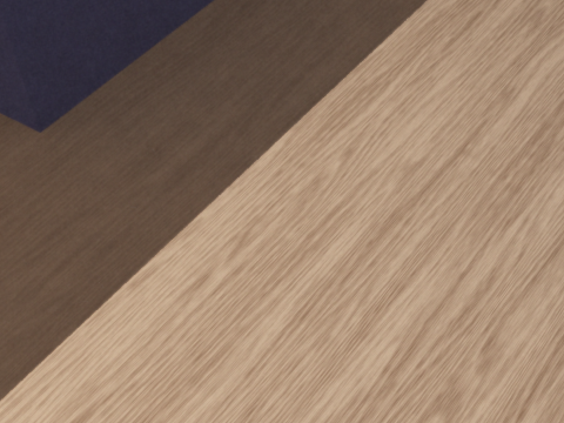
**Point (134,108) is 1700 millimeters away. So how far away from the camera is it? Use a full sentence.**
Point (134,108) has a depth from the camera of 1700 millimeters.

